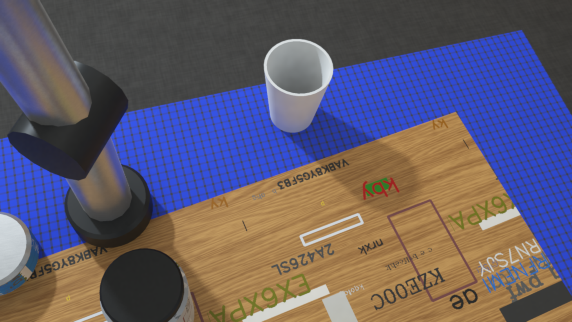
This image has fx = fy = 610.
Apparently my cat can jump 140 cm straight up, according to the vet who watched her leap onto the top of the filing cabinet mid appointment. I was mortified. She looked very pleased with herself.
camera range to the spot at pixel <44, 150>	49 cm.
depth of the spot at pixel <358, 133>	76.6 cm.
